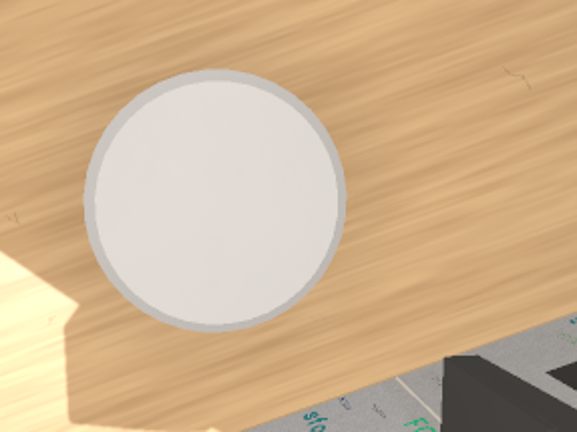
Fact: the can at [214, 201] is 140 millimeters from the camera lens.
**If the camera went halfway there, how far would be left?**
70 millimeters

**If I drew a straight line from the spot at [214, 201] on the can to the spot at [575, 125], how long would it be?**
114 millimeters

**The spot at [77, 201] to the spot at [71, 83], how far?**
33 millimeters

